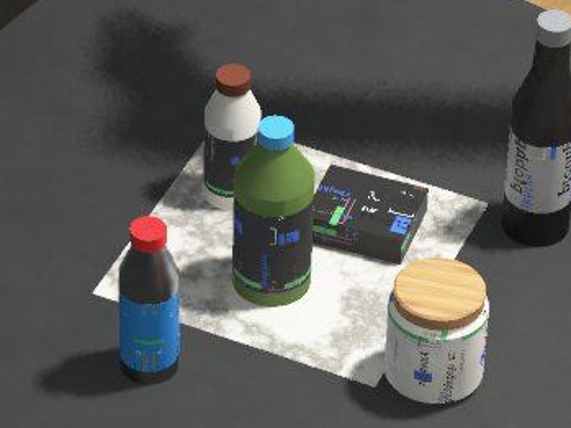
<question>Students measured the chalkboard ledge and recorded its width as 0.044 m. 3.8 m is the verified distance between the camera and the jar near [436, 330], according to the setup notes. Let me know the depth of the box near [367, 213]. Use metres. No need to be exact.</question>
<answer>around 4.1 m</answer>
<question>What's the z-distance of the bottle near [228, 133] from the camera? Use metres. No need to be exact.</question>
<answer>around 4 m</answer>
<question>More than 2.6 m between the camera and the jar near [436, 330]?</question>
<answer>yes</answer>
